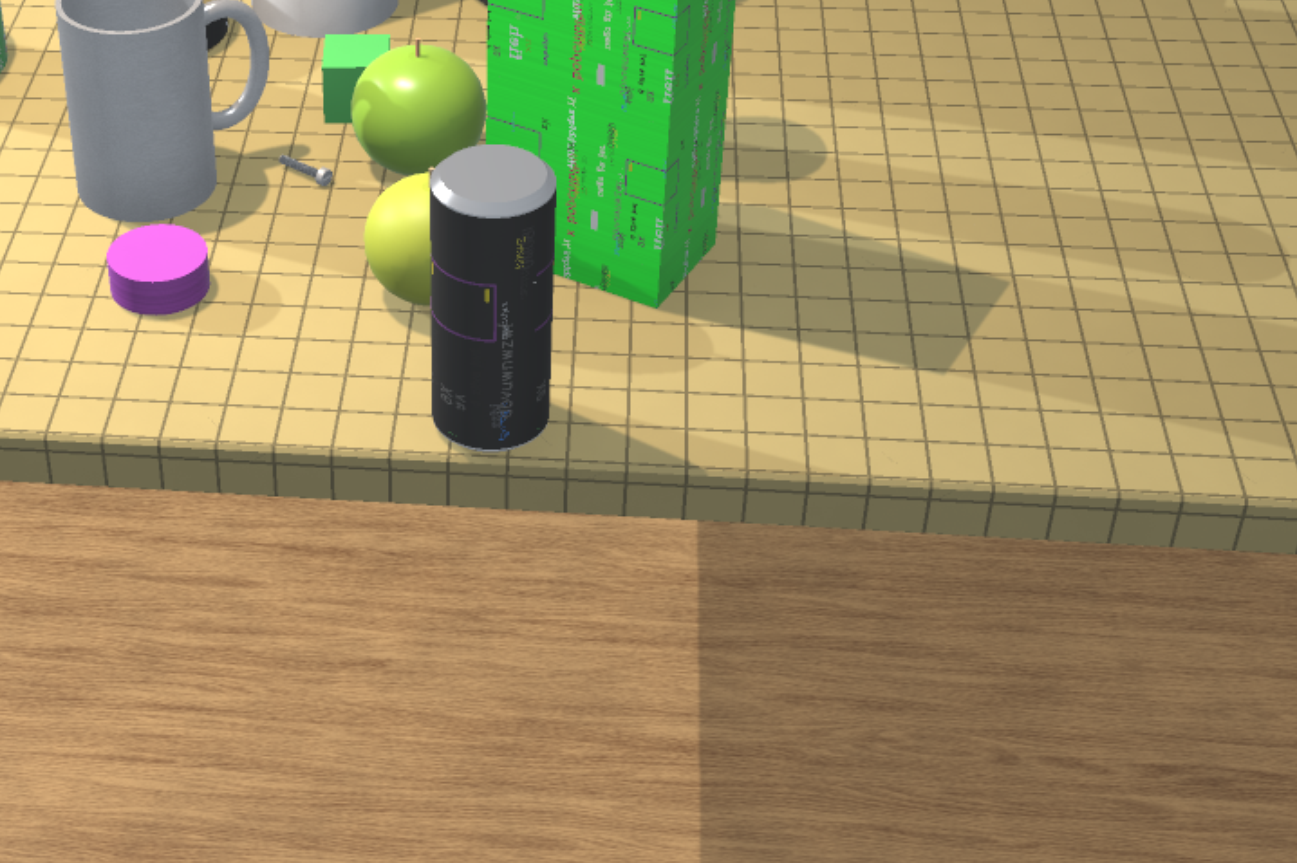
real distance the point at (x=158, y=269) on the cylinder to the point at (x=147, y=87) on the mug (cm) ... 9
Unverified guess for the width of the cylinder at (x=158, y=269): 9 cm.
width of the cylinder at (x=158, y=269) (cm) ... 5
